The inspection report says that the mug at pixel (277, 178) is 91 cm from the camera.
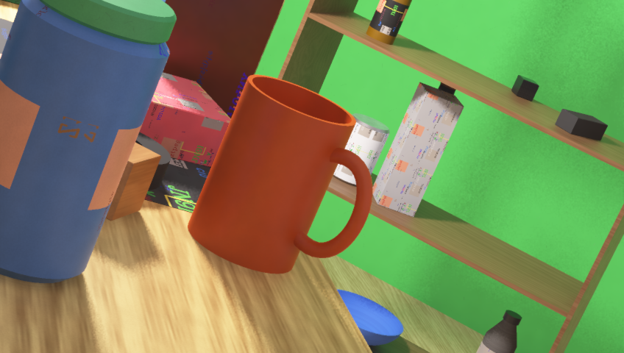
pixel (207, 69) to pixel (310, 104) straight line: 23.5 cm
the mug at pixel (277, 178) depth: 91 cm
